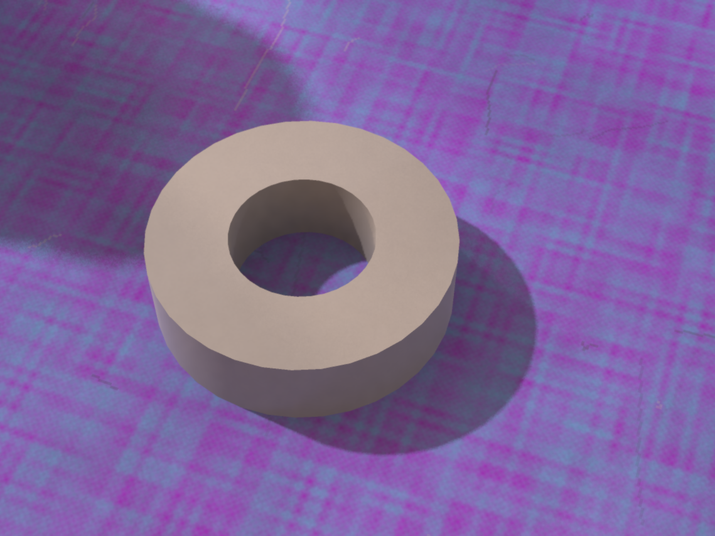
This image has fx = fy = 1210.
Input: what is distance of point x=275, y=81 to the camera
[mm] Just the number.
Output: 314
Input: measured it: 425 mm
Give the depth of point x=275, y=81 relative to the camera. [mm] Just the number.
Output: 425
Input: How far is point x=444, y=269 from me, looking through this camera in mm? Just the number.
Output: 344
